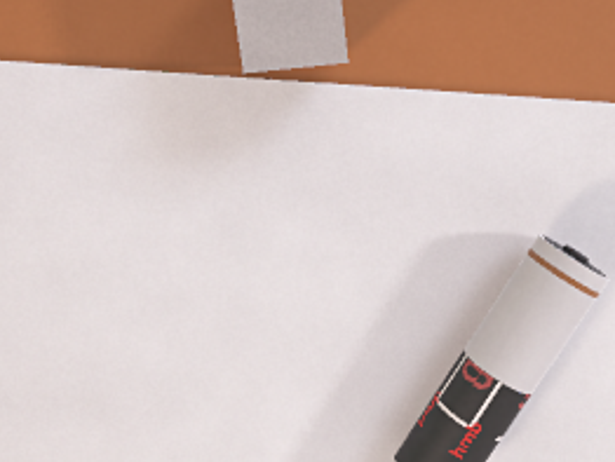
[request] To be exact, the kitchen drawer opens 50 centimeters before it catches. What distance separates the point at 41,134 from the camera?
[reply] In camera coordinates, the point at 41,134 has a depth of 24.4 centimeters.
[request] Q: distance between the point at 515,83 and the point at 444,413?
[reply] The point at 515,83 and the point at 444,413 are 8.4 centimeters apart.
